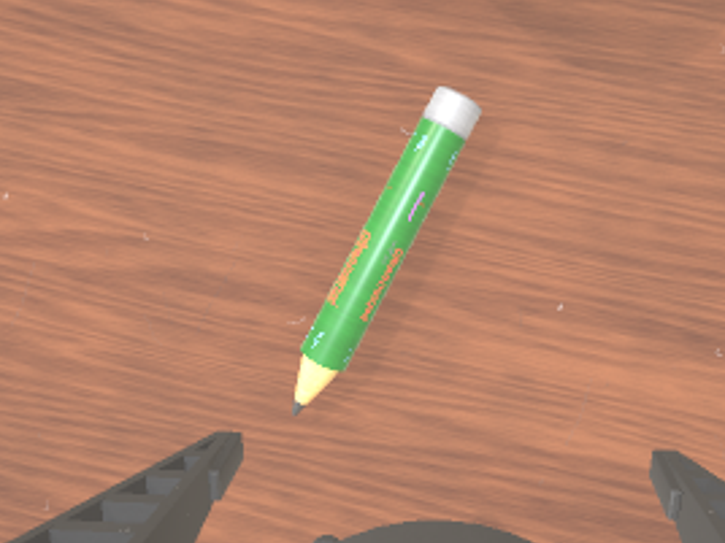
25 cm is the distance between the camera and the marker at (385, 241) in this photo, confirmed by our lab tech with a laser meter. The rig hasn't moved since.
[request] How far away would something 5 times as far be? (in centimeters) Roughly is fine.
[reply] It works out to 125 cm.
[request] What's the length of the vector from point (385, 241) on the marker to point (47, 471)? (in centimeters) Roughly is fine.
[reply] 18 cm
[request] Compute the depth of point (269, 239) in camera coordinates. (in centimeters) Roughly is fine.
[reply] Depth: 28 cm.
